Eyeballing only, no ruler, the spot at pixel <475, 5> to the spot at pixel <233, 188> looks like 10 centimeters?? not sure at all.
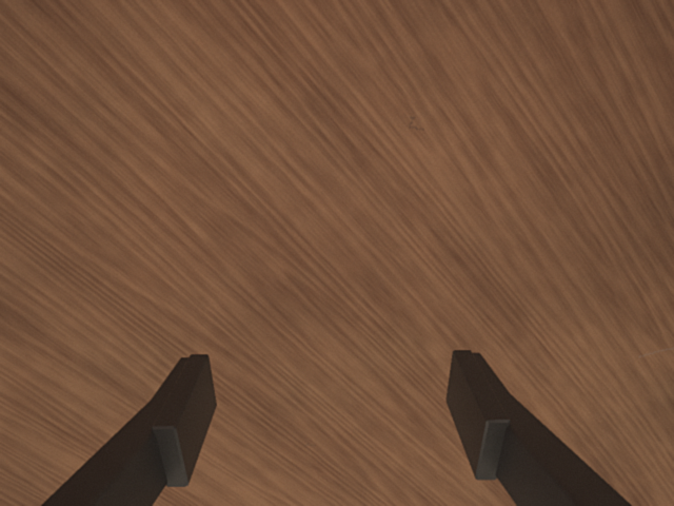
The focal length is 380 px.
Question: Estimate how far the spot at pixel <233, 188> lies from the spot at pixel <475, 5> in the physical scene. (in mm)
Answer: I'd say 89 mm.

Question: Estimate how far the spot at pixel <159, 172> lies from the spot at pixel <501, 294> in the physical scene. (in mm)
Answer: Around 127 mm.

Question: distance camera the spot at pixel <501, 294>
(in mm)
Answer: About 142 mm.

